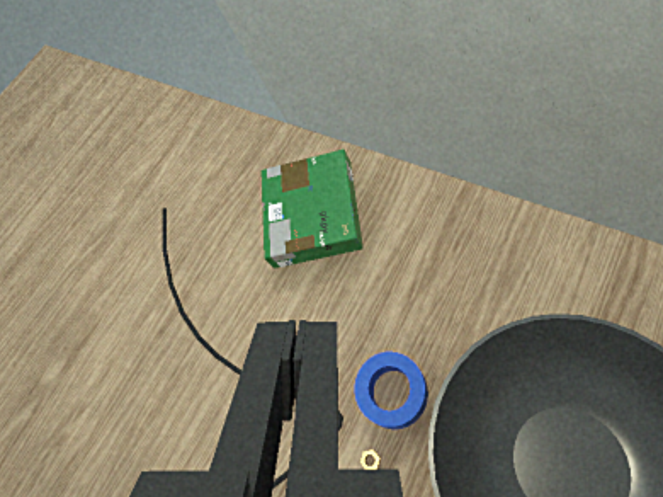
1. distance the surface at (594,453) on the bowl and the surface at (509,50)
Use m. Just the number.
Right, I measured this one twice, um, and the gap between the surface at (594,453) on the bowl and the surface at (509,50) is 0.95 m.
0.95
